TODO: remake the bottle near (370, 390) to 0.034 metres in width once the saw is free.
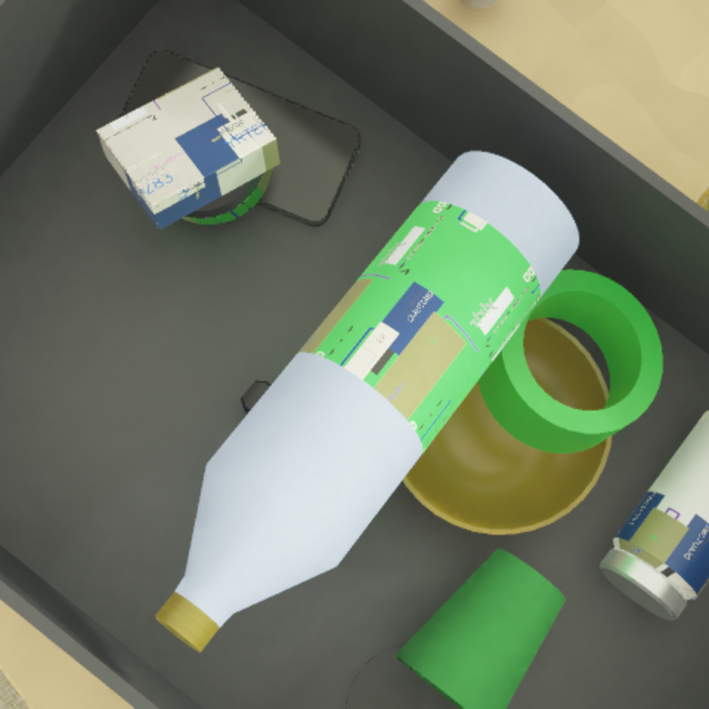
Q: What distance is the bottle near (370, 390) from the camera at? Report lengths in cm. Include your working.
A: True span: about 8.5 cm
Edge pixels: (294, 359), (419, 455)
Span in the image = sqrt((419 - 294)^2 + (455 - 359)^2) = 158 px
Focal length: about 1360 px
Depth = focal length * true span / span in the image = 1360 * 8.5 / 158 = 73.2 cm
